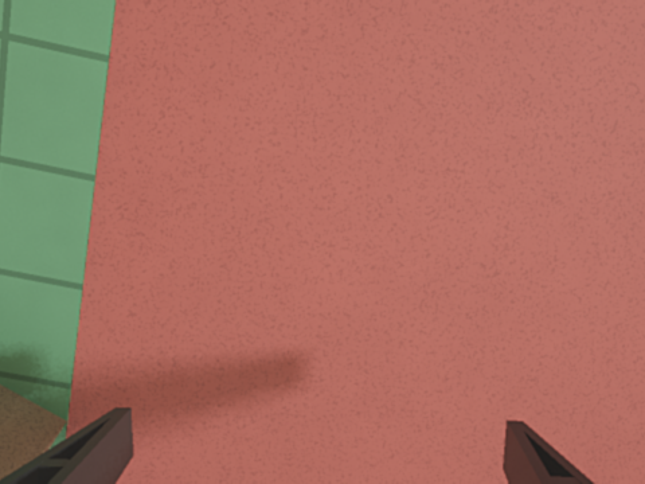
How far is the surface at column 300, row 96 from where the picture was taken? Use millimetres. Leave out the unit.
196
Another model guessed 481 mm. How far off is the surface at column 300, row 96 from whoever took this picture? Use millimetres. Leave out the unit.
196
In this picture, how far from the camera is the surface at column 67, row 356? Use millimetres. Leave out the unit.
219
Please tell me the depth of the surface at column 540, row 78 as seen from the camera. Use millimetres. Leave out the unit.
194
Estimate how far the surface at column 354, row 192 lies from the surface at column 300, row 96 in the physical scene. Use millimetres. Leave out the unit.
38
